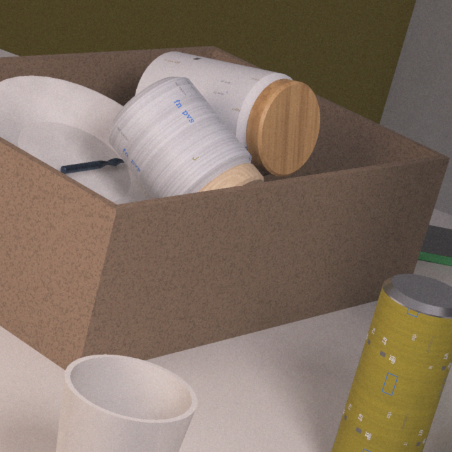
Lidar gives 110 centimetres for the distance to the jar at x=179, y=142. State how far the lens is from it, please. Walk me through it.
Distance from the camera = 110.0 cm (your figure)
No estimate is needed, so the answer is 110.0 cm.
